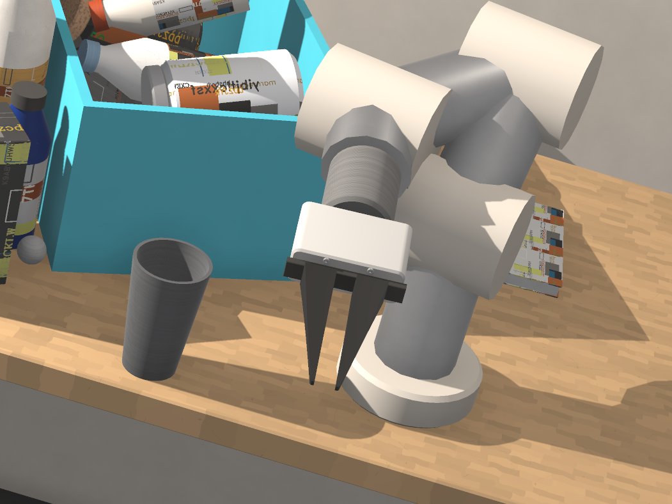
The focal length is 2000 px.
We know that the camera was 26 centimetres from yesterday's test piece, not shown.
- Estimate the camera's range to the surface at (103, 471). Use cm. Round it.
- Around 265 centimetres.
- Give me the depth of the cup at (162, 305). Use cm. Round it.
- Around 162 centimetres.
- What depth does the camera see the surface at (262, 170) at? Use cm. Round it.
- Around 177 centimetres.
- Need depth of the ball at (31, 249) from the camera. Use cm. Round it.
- Around 176 centimetres.
